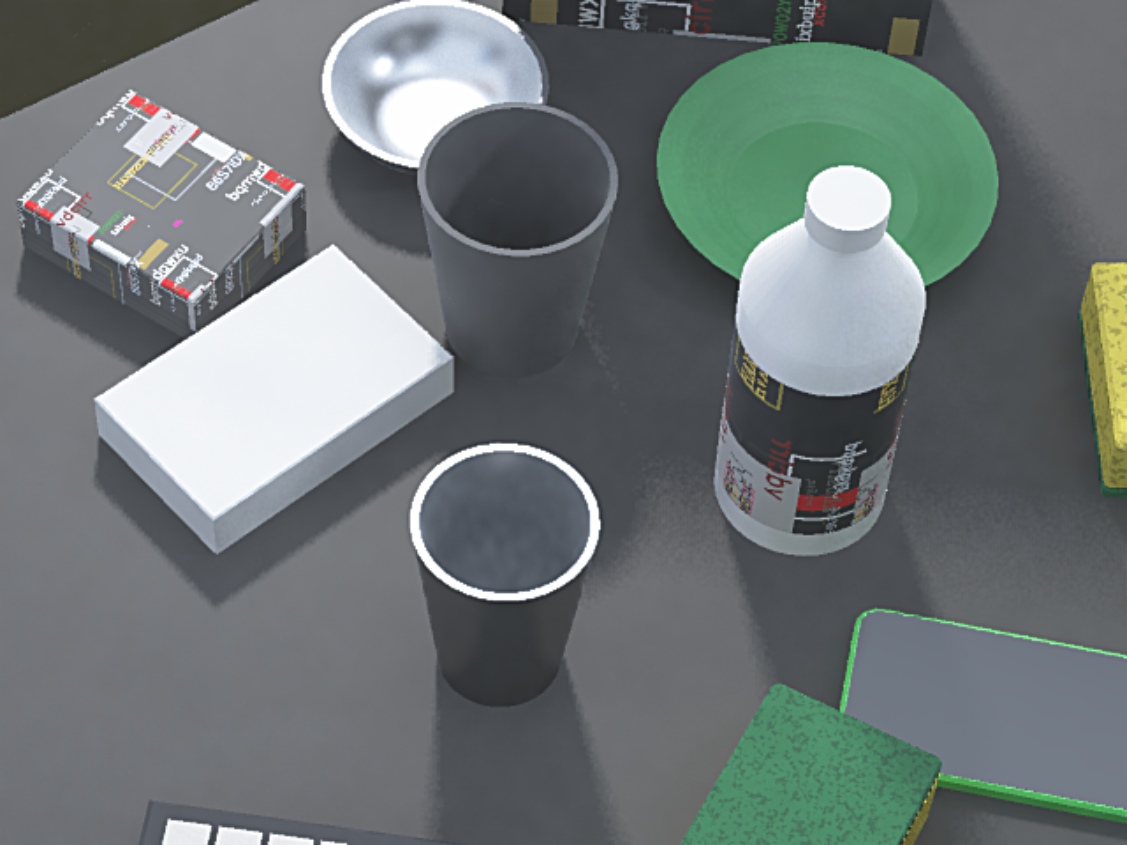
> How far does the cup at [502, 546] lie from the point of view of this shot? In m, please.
Approximately 1.22 m.
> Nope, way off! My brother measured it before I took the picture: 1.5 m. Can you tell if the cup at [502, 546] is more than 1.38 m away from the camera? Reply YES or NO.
YES.
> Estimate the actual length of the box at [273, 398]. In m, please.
0.15 m end to end.
